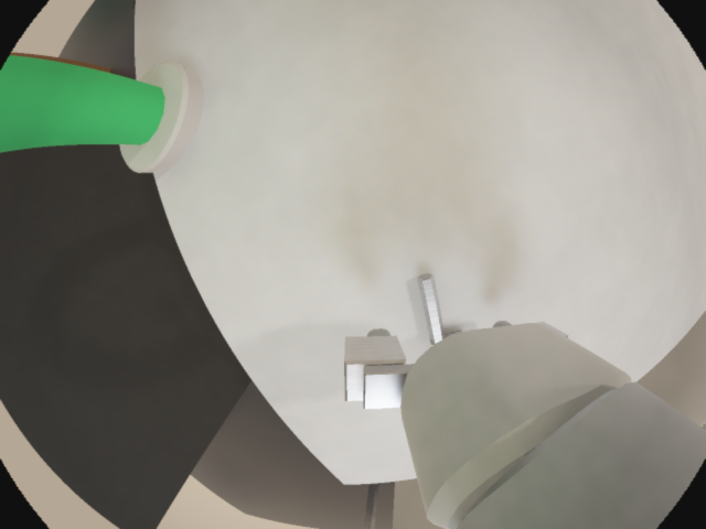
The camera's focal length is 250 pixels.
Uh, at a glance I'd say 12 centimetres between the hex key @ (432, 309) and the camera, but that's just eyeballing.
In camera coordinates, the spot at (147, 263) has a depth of 41.4 centimetres.
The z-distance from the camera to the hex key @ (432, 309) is 14.2 centimetres.
